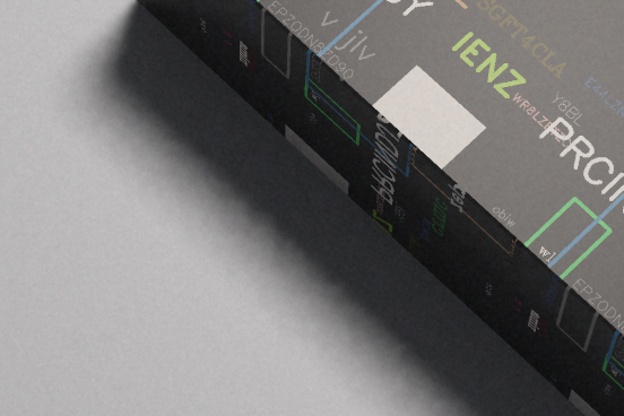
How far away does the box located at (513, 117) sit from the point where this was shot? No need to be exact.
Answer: 76 cm
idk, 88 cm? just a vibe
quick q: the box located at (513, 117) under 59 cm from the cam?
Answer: no
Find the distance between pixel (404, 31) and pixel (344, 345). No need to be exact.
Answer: 9 cm
